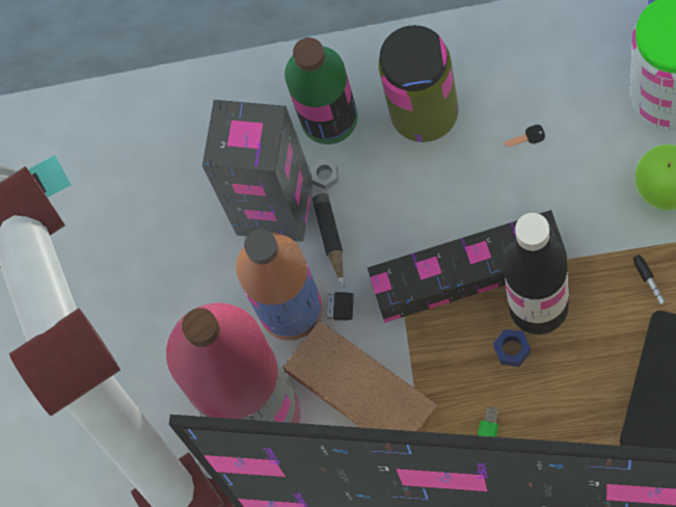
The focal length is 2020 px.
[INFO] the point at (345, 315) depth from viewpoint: 6.7 feet.
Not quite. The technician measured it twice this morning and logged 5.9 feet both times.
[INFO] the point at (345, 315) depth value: 5.9 feet.
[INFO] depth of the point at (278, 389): 5.5 feet.
